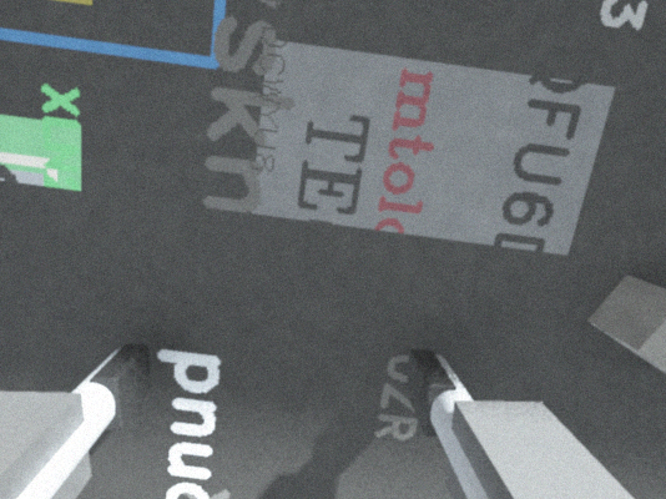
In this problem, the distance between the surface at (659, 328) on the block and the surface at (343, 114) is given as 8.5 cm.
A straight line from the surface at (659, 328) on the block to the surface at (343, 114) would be 8.5 cm long.
